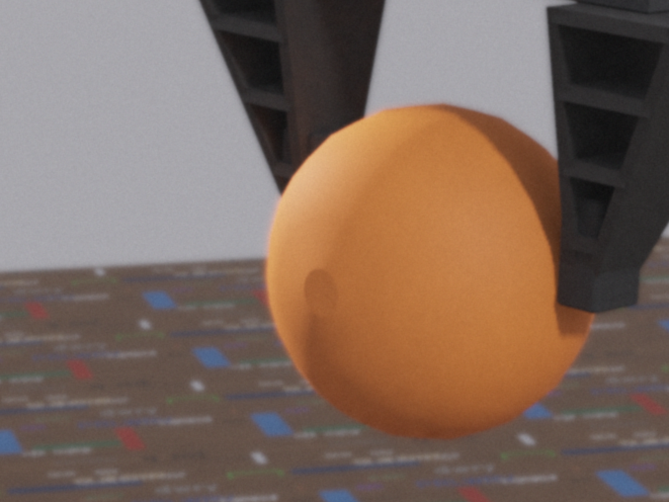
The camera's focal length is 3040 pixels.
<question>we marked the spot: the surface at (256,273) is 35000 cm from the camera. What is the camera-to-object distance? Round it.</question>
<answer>35000 cm can't be right. It looks like about 485 cm.</answer>
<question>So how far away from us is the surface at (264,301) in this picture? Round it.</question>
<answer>around 466 cm</answer>
